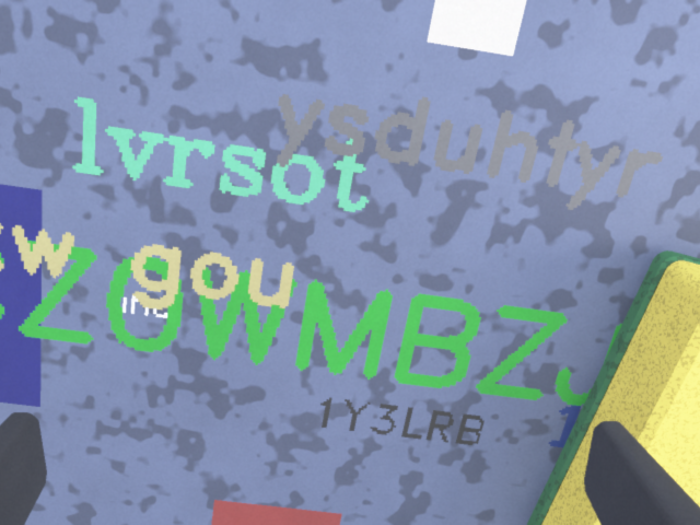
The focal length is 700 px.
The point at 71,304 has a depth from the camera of 7 inches.
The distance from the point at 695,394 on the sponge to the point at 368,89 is 4 inches.
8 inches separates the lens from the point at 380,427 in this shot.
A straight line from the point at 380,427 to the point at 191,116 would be 4 inches long.
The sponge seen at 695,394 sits 7 inches from the camera.
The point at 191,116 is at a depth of 7 inches.
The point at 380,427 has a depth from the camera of 8 inches.
